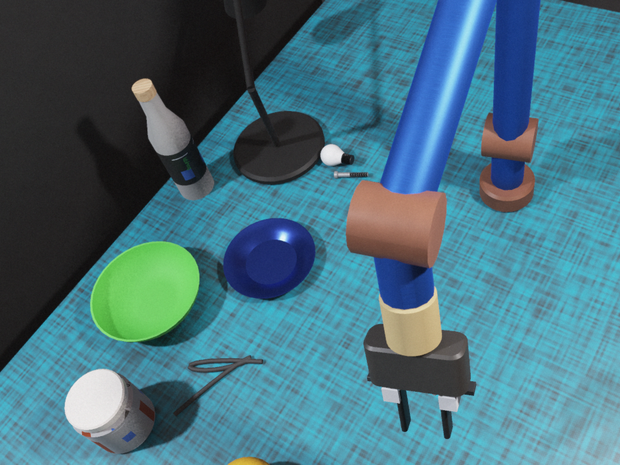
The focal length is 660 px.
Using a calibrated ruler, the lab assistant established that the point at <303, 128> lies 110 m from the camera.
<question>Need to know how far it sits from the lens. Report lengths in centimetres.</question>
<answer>It looks closer to 113 cm, so I'd double-check that 110 m.</answer>
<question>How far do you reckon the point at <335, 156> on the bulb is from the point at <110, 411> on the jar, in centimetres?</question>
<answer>around 51 cm</answer>
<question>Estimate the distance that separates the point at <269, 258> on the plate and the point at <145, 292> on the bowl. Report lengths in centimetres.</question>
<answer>around 20 cm</answer>
